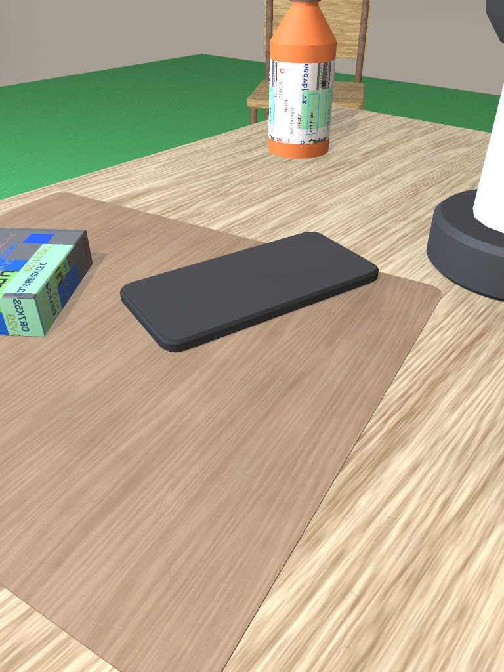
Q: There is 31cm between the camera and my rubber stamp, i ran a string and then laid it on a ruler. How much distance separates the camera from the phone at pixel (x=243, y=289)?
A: 33.5cm
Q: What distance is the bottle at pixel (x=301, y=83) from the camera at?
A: 53.4cm
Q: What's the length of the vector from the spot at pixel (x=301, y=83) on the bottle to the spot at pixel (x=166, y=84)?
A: 452.7cm
